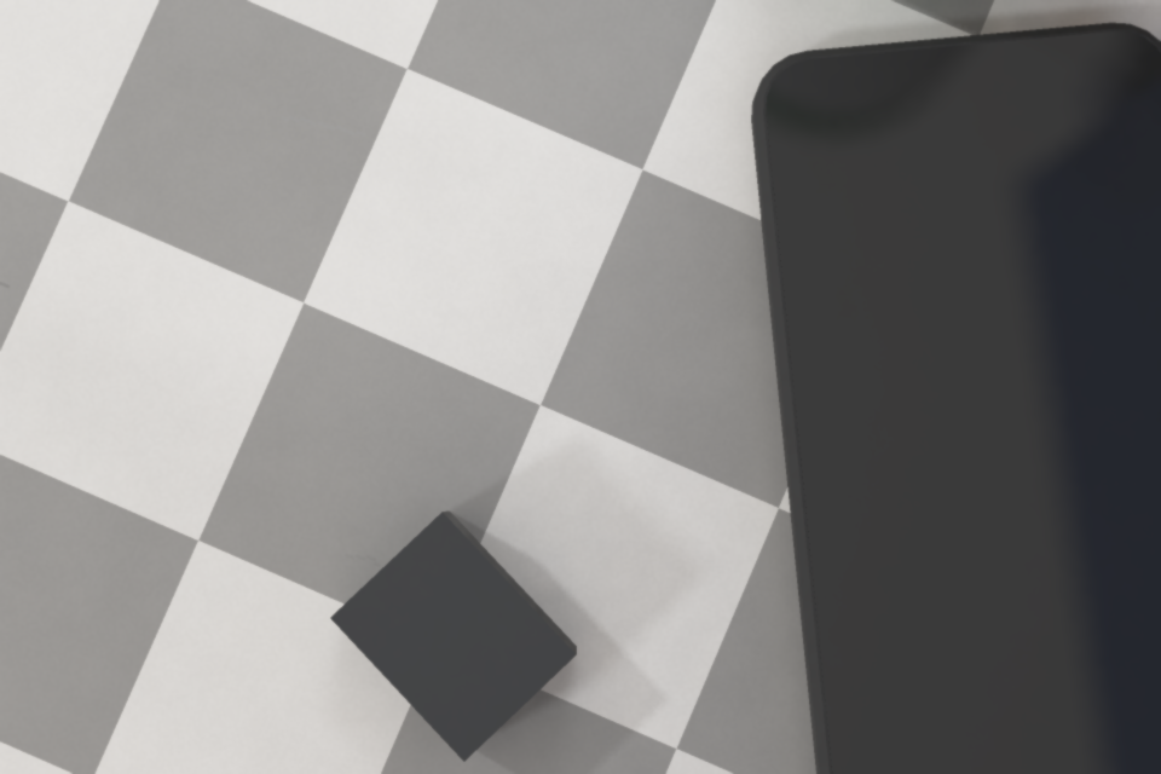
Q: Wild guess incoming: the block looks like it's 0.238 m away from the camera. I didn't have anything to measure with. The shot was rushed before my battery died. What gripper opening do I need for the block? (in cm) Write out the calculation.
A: Distance from the camera ≈ 30.5 cm
Endpoints: (388, 563), (521, 705)
Size in the image = √((521 - 388)² + (705 - 563)²) = 195 px
Focal length ≈ 1840 px
Actual size = distance from the camera × size in the image / focal length = 30.5 × 195 / 1840 = 3.2 cm
